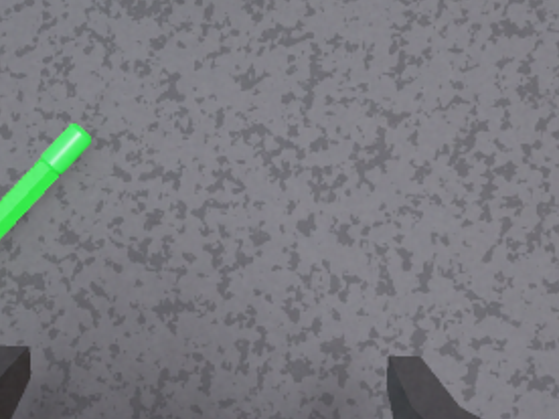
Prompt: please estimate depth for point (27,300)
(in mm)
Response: 239

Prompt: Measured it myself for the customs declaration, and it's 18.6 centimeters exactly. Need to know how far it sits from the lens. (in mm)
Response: 186

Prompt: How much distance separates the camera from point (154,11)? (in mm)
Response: 194

